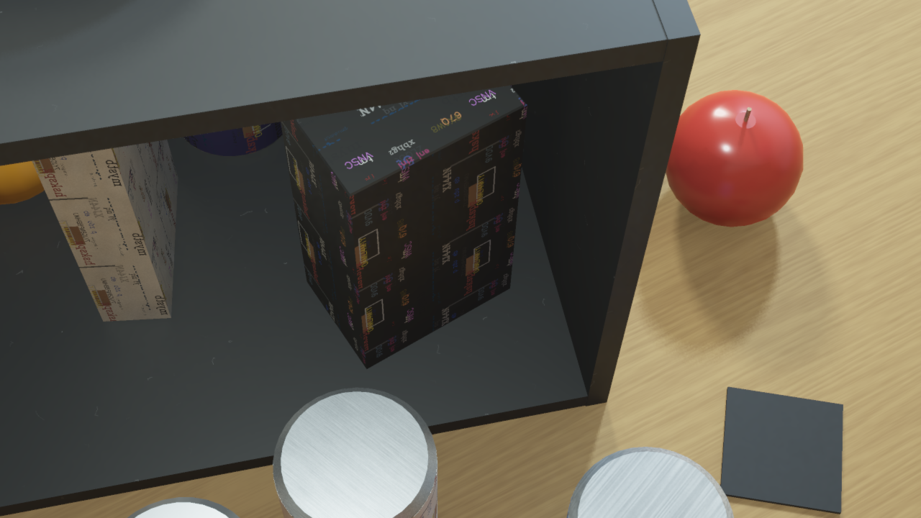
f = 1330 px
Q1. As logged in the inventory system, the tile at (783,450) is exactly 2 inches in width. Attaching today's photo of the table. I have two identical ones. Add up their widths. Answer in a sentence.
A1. It works out to 4 inches.

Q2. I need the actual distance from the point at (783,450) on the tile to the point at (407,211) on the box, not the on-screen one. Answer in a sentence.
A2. I get 7.9 inches.

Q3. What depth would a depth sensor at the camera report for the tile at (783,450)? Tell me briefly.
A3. 22.5 inches from the camera.

